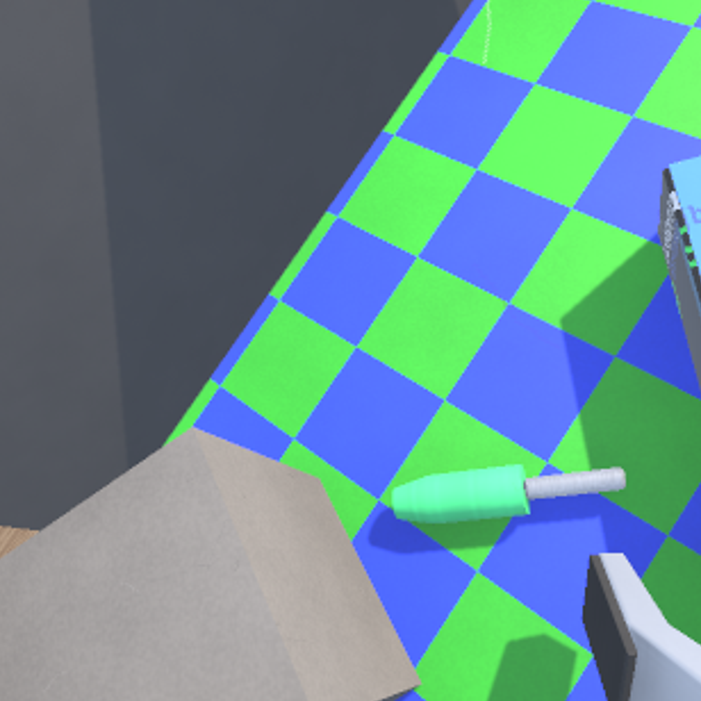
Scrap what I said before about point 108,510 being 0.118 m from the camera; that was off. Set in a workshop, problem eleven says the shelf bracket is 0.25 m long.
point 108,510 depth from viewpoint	0.104 m.
